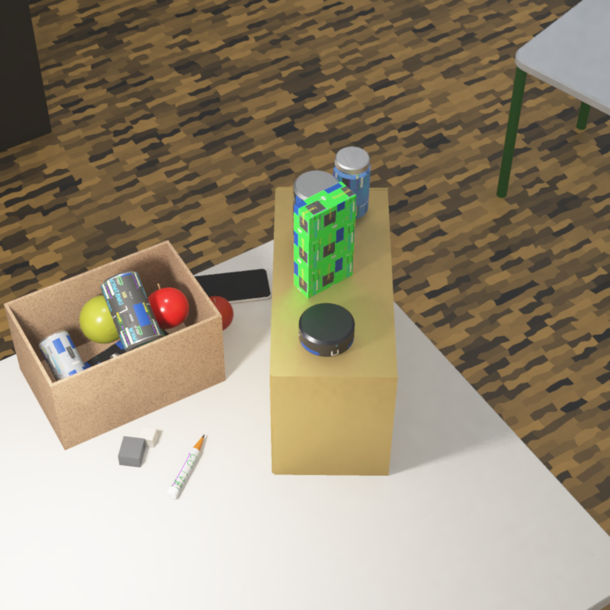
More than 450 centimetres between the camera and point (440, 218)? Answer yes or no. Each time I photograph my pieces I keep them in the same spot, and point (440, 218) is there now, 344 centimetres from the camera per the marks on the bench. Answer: no
